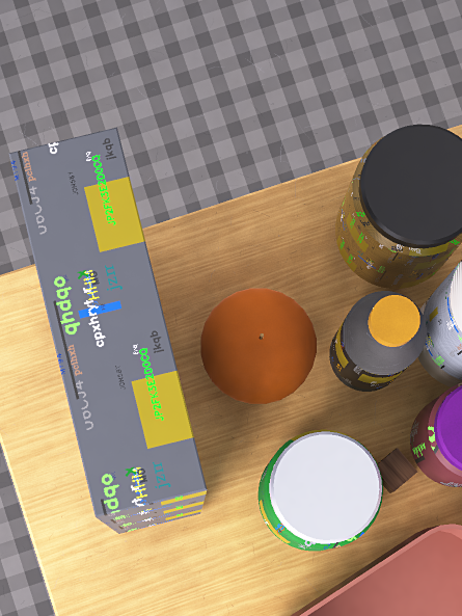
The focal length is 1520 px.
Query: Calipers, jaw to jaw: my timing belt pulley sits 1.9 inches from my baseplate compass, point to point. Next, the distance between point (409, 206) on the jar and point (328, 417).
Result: The segment joining point (409, 206) on the jar and point (328, 417) has a length of 7.2 inches.
